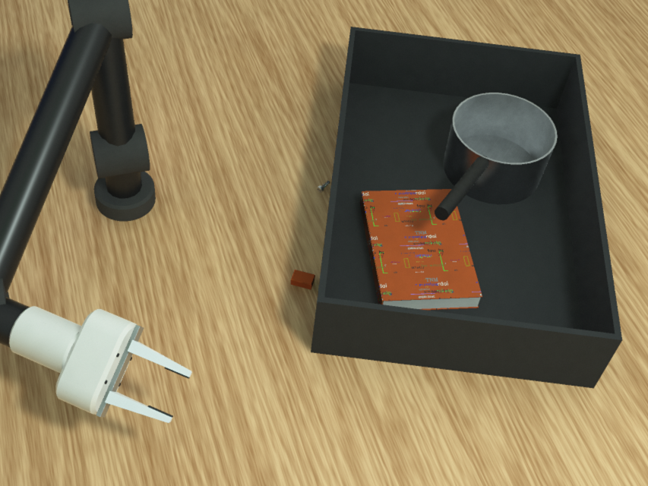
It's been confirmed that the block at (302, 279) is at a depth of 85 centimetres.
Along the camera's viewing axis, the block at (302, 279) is 85 centimetres out.
